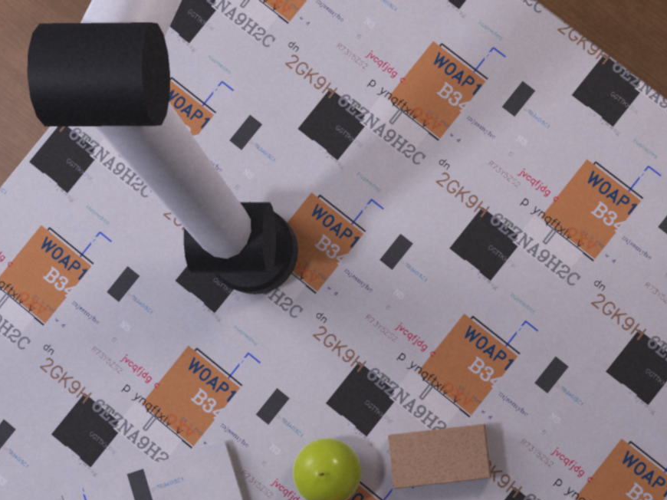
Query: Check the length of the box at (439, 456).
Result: 8.7 cm
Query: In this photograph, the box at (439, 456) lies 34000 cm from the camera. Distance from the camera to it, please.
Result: It looks closer to 117.5 cm, so I'd double-check that 34000 cm.
